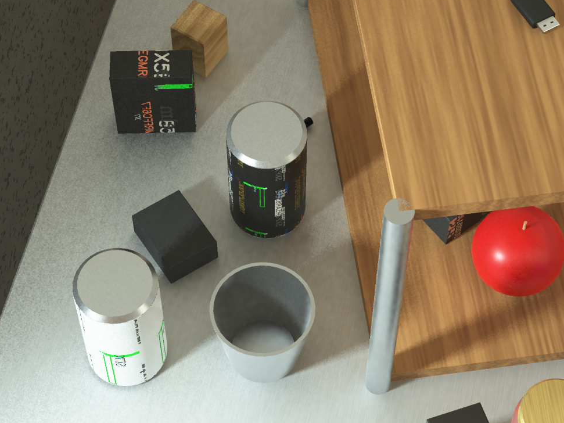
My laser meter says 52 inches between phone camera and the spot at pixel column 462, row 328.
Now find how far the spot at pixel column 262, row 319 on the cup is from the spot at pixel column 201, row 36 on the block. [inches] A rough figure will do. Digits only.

11

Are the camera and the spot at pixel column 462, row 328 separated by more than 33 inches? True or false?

true

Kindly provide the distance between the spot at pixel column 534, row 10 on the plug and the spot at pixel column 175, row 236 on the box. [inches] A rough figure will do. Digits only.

15

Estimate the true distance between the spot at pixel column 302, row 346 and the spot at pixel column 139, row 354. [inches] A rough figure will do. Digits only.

5

